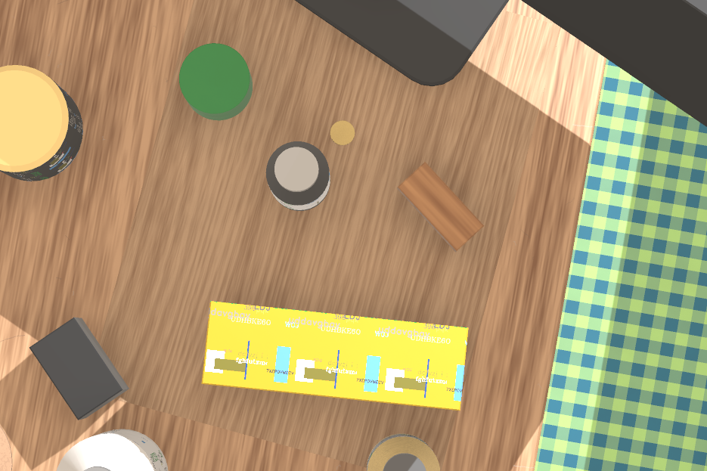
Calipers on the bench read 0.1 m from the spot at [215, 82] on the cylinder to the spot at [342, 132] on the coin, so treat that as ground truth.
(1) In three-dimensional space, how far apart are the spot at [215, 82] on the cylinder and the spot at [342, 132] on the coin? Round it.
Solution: 0.1 m
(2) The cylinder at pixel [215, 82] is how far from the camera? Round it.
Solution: 1.8 m
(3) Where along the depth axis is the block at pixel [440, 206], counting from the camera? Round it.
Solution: 1.8 m
